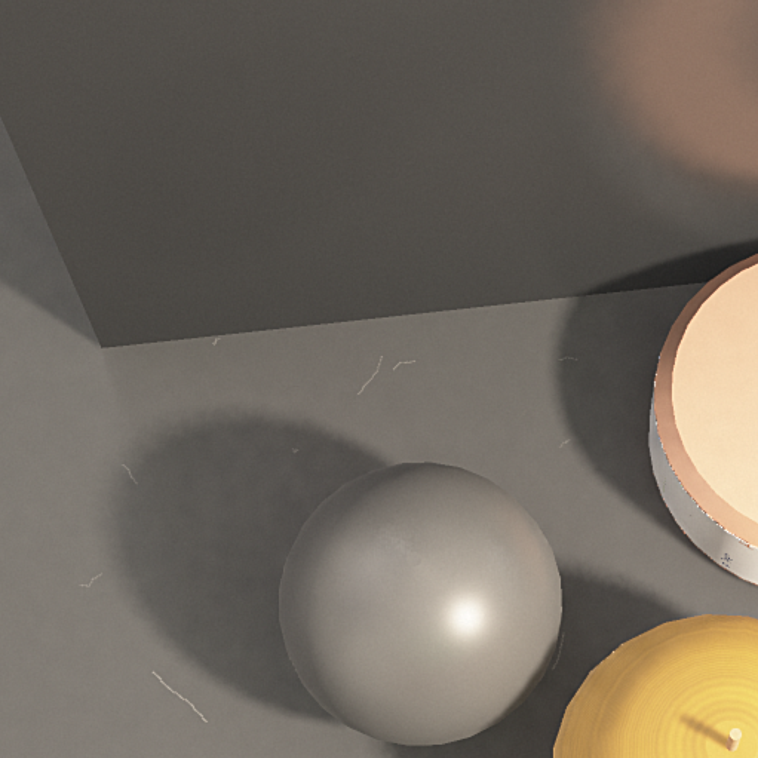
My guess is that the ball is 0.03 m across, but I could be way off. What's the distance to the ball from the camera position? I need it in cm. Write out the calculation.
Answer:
Actual span ≈ 6.5 cm
Edges: (279, 604), (561, 604)
Span in pixels = 561 - 279 = 282 px
Focal length ≈ 2280 px
Distance = focal length * actual span / span in pixels = 2280 * 6.5 / 282 = 52.6 cm
